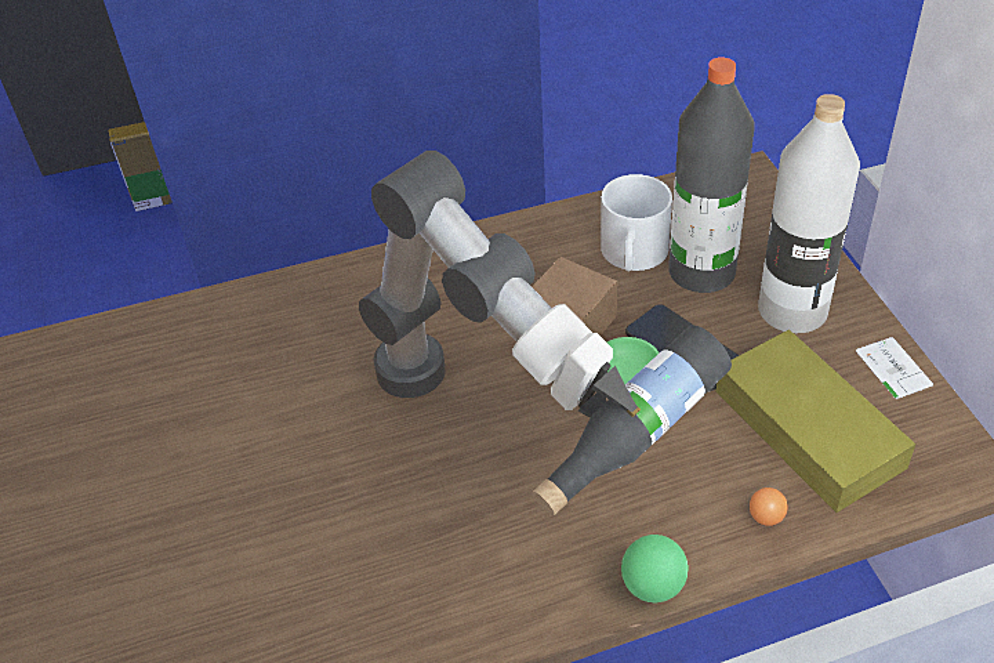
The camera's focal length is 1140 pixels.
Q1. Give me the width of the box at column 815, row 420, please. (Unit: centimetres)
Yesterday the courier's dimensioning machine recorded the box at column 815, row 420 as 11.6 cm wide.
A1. 11.6 cm

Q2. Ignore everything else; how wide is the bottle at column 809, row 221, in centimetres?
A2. 8.4 cm

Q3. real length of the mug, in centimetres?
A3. 12.7 cm

